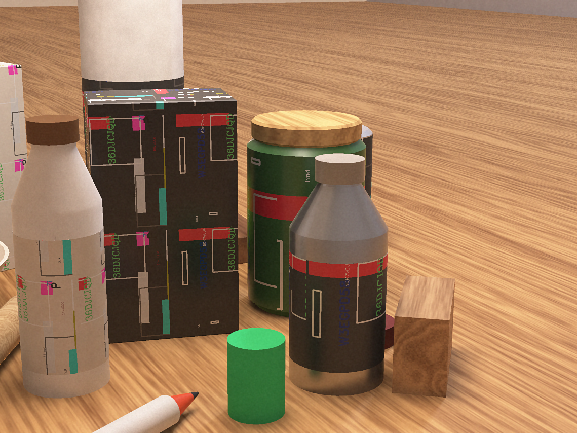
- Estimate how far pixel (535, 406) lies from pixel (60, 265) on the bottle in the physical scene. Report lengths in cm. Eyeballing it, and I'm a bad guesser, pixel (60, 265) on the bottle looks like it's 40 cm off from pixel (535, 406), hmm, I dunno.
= 29.1
